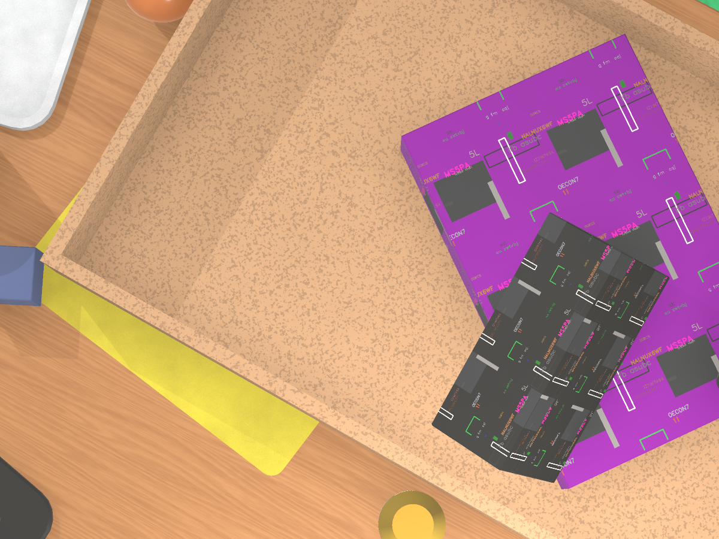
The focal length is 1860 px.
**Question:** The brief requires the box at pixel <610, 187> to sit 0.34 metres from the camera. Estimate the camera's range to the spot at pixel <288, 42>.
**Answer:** ~1.49 metres

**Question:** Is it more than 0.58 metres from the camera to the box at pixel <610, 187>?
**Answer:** yes

